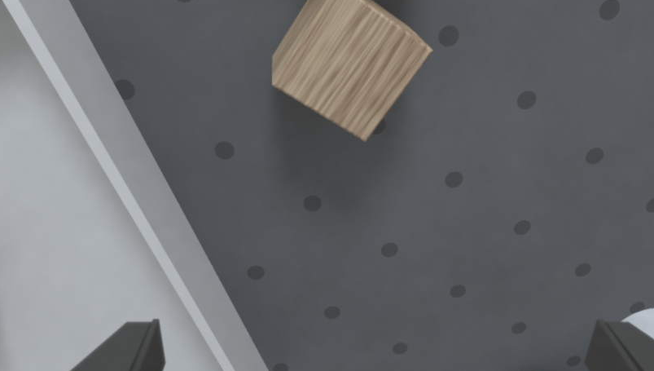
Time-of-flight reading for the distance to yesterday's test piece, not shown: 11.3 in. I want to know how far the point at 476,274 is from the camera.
roughly 10.9 in
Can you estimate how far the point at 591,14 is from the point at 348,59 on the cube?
roughly 4.3 in
